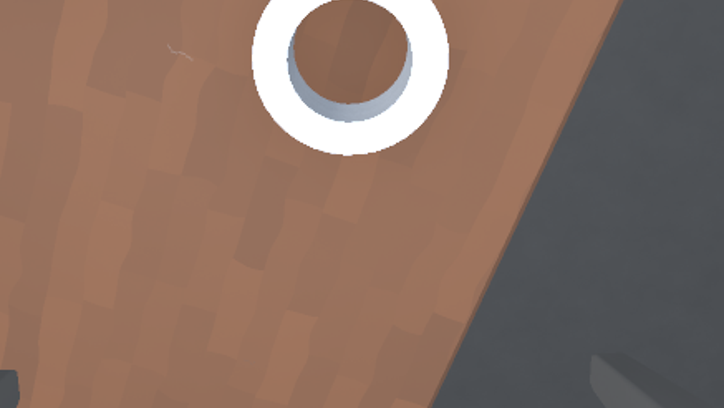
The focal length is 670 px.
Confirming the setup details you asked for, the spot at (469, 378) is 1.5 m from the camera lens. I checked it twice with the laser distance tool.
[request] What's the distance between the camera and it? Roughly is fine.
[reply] 1.5 m
